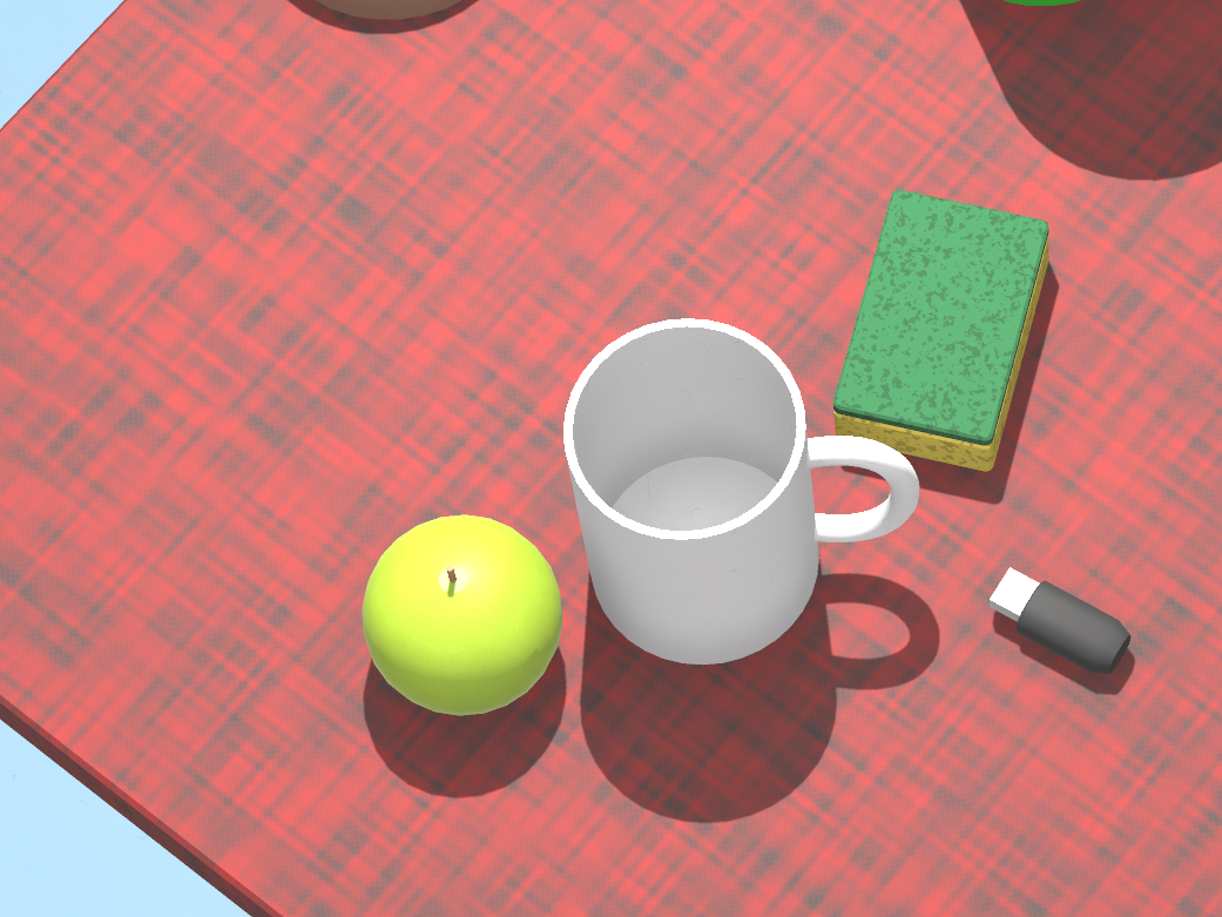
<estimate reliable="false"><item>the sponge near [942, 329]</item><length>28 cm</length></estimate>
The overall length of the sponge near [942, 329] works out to 9 cm.
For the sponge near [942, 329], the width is 6 cm.
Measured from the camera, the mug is 186 cm away.
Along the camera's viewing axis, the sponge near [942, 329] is 185 cm out.
